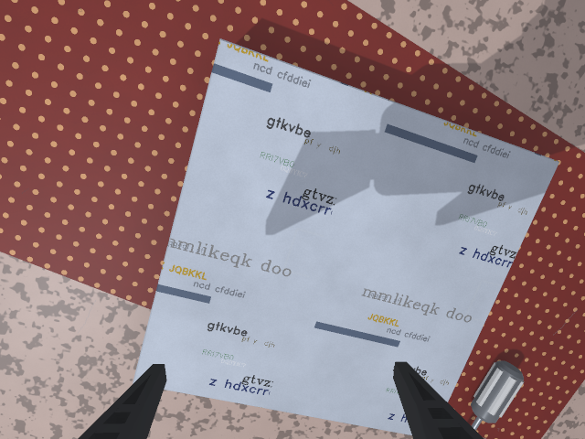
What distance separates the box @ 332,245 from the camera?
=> 0.225 m
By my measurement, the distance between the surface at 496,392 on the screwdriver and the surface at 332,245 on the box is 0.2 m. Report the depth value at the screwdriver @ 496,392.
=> 0.295 m
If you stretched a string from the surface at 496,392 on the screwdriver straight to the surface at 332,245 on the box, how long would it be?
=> 0.2 m
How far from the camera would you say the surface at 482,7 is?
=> 0.24 m
